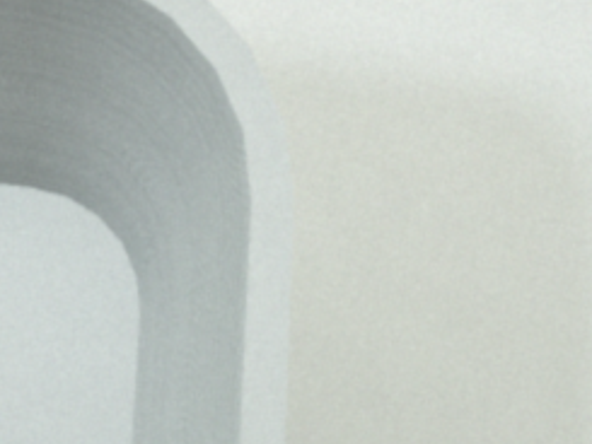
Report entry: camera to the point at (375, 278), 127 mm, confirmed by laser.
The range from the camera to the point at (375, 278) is 127 mm.
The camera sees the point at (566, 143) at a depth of 140 mm.
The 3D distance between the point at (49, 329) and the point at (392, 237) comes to 48 mm.
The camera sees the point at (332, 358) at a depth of 123 mm.
